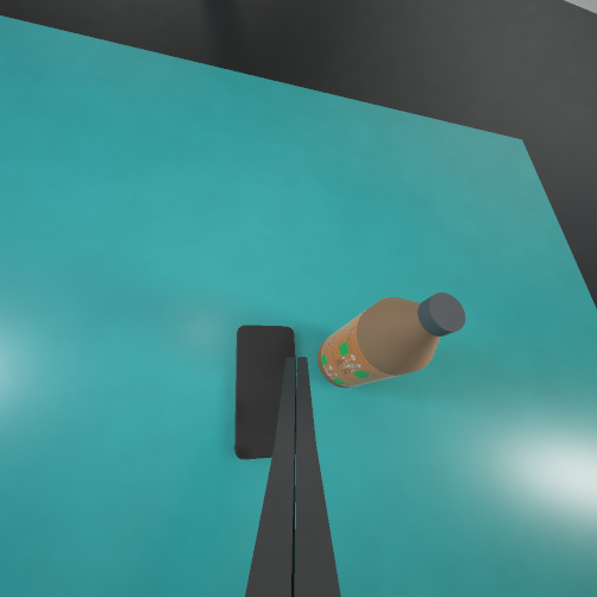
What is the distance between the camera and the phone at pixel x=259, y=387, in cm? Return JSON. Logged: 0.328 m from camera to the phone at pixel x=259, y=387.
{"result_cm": 32.8}
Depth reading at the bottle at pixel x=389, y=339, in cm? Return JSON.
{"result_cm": 23.9}
